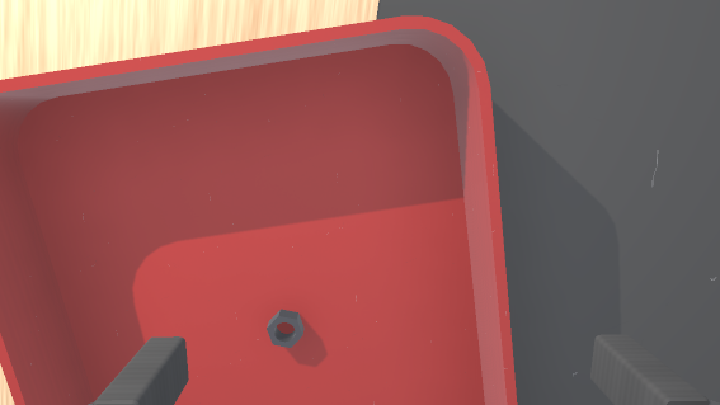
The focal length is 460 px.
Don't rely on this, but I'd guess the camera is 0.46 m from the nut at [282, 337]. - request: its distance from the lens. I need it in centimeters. 18.7 centimeters, roughly.
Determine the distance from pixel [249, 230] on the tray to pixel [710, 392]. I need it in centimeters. Looks like 21.5 centimeters.
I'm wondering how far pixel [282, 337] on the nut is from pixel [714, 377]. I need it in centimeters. ~19.1 centimeters
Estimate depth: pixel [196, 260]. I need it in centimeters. Roughly 18.3 centimeters from the viewpoint.
